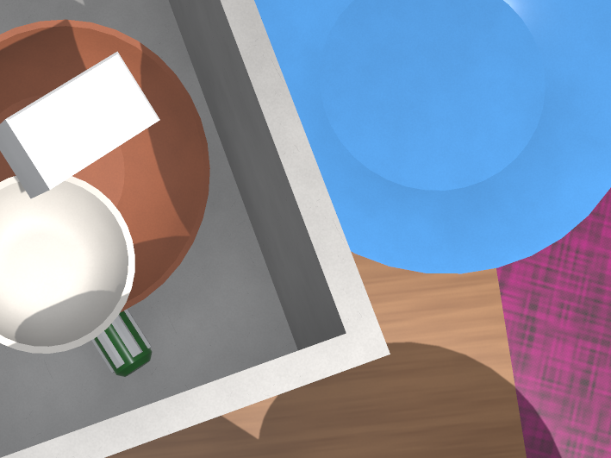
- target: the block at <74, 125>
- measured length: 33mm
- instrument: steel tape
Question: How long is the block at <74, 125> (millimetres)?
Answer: 33mm

